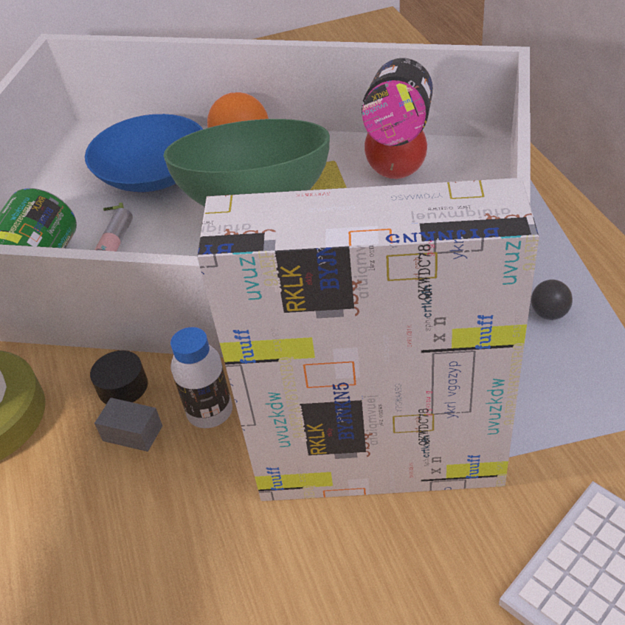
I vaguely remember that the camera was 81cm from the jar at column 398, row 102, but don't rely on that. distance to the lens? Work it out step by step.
Physical size ≈ 6.3 cm
Endpoints: (368, 87), (427, 116)
Size in the image = sqrt((427 - 368)^2 + (116 - 87)^2) = 66 px
Focal length ≈ 820 px
Distance = focal length * physical size / size in the image = 820 * 6.3 / 66 = 78.3 cm
